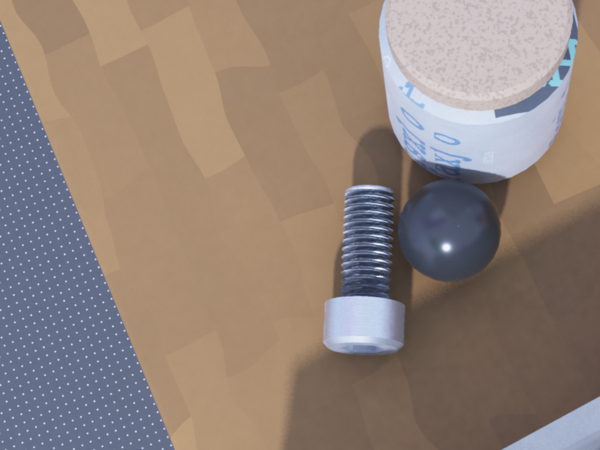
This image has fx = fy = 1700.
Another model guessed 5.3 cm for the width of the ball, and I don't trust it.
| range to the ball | 63.6 cm |
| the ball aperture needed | 3.9 cm |
